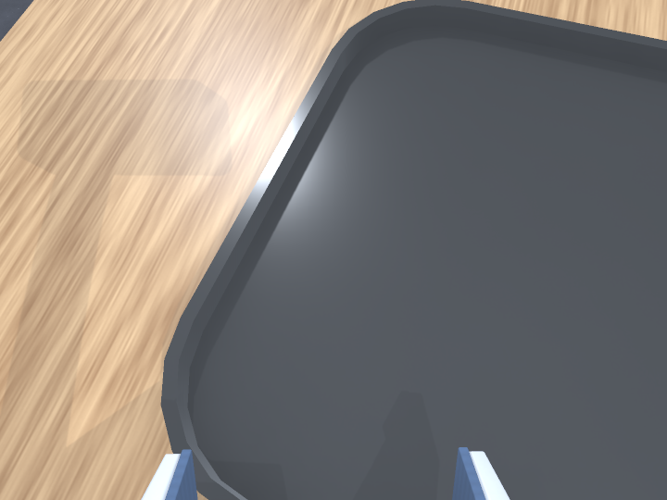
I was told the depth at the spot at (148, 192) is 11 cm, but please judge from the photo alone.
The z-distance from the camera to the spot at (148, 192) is 20 cm.
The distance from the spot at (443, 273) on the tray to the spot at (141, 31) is 18.1 cm.
